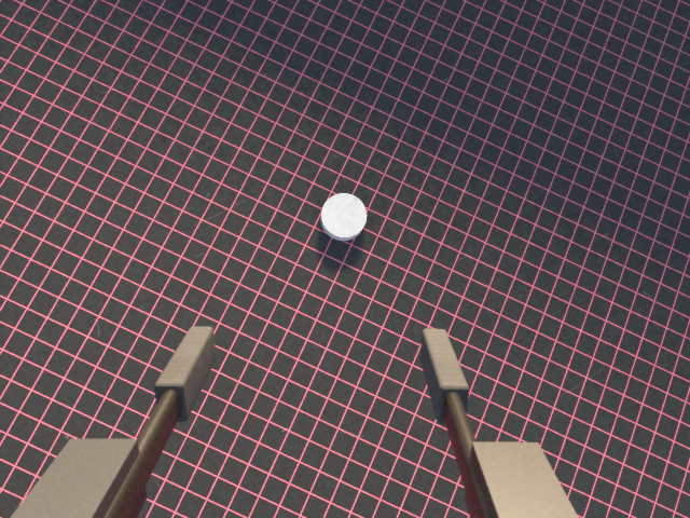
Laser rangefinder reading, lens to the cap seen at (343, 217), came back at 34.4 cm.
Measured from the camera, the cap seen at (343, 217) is 34.4 cm away.
